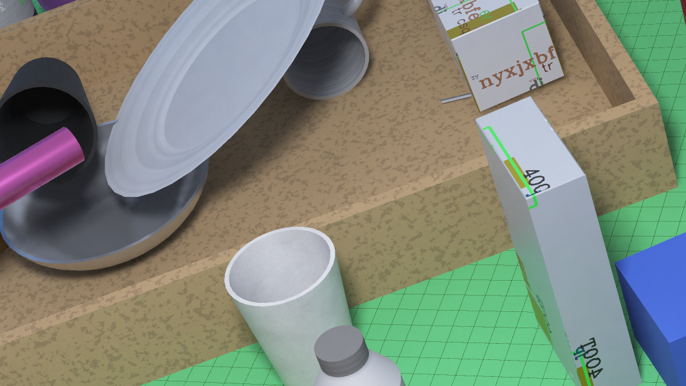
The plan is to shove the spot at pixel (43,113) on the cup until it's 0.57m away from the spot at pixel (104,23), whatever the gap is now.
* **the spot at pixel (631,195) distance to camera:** 1.4m
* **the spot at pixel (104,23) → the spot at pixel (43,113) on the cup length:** 0.11m
